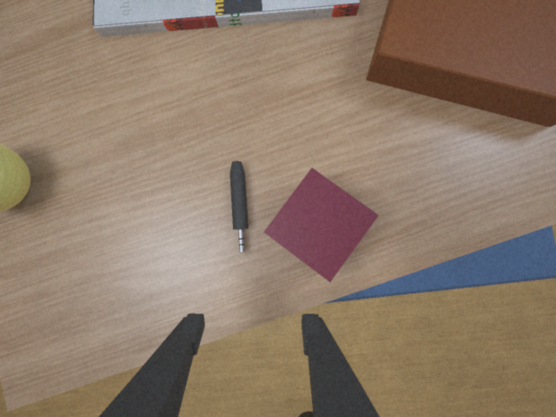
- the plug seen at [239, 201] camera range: 182 millimeters
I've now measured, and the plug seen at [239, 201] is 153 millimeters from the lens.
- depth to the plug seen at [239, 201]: 153 millimeters
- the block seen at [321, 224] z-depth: 125 millimeters
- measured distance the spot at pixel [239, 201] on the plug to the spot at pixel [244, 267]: 34 millimeters
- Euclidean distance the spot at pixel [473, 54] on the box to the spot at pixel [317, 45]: 75 millimeters
